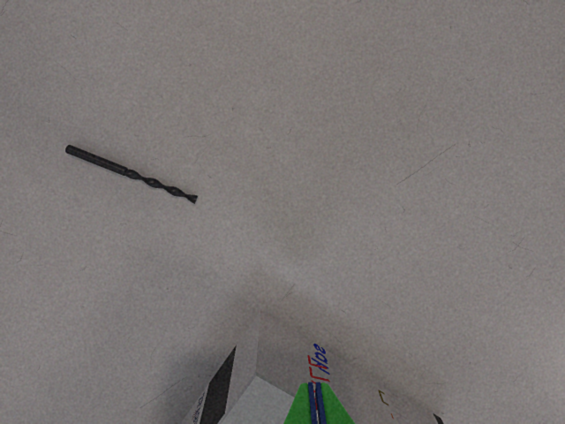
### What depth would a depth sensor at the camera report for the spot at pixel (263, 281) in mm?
187 millimetres

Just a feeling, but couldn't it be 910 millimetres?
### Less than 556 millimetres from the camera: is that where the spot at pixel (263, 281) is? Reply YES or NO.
YES

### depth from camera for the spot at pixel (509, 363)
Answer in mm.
199 millimetres

